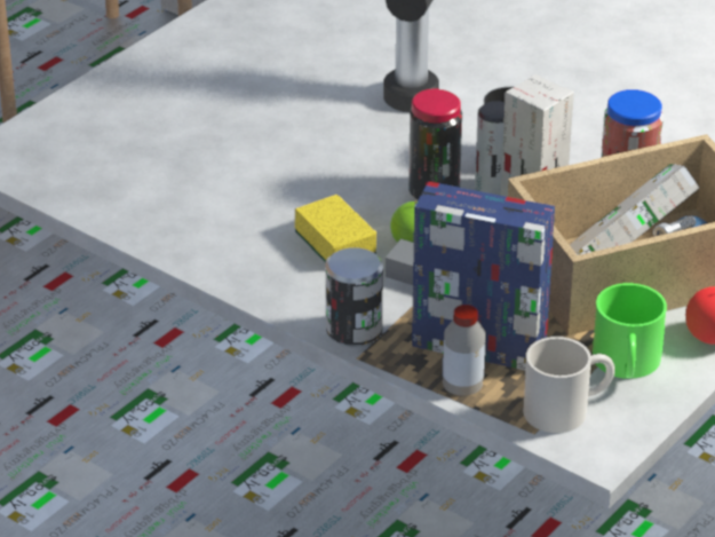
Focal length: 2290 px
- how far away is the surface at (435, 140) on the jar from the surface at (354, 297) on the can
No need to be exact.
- 0.3m.
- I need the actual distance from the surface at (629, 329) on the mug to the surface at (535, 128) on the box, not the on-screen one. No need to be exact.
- 0.4m.
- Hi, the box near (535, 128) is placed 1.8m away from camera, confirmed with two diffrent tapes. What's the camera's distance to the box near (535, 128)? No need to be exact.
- 1.8m.
